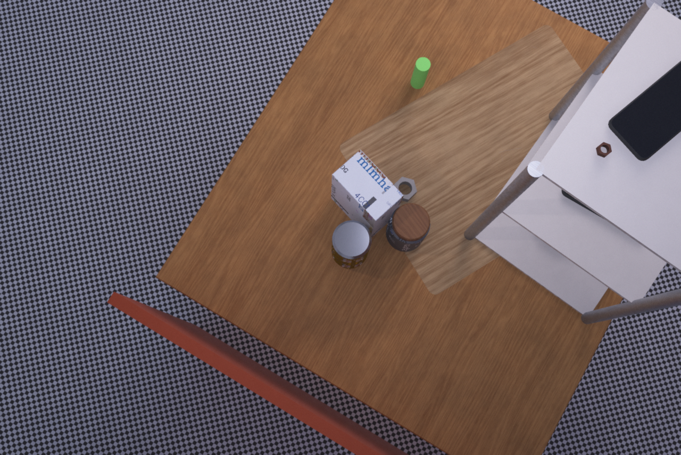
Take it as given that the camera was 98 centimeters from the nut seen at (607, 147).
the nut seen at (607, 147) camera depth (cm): 98
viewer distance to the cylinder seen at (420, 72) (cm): 140
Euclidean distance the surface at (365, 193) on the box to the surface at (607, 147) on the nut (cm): 41
